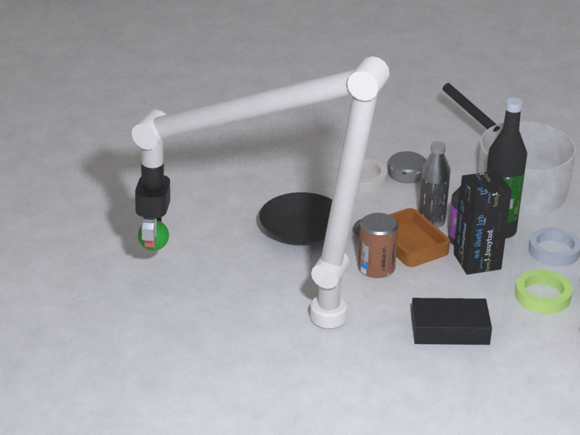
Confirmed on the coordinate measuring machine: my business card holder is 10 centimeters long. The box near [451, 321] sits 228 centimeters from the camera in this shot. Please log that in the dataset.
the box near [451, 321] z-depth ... 228 centimeters
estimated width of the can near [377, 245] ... 7 centimeters
